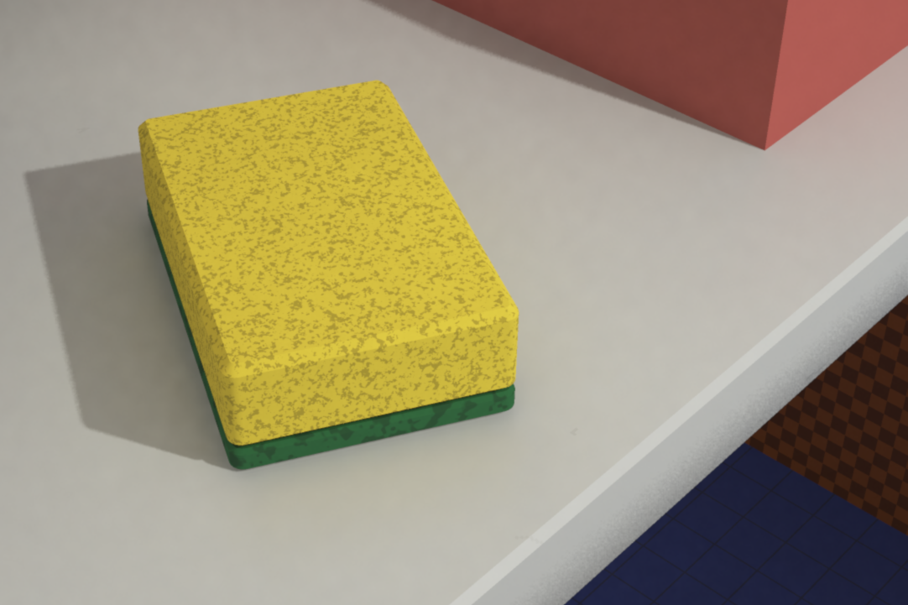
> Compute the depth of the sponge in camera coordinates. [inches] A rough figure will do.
14 in
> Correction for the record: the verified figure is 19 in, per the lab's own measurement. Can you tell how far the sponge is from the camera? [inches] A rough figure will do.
19 in
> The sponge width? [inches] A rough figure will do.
4 in
